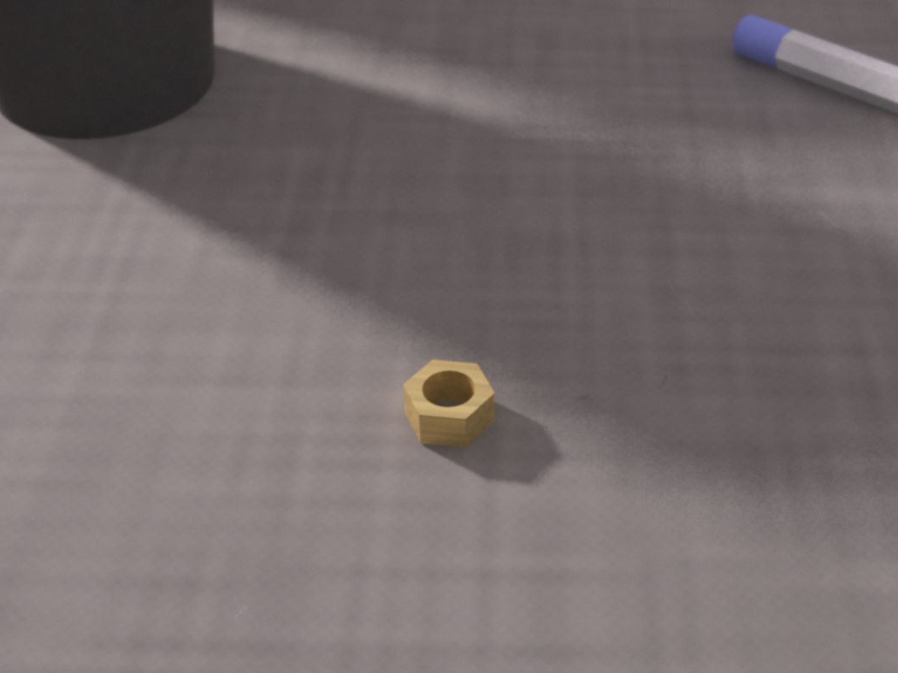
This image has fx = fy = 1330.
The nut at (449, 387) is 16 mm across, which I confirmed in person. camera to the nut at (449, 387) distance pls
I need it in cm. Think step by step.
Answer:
Actual size ≈ 1.6 cm (given)
Edge pixels: (404, 403), (493, 403)
Apparent size = 493 - 404 = 89 px
Distance from the camera = focal length * actual size / apparent size = 1330 * 1.6 / 89 = 23.9 cm
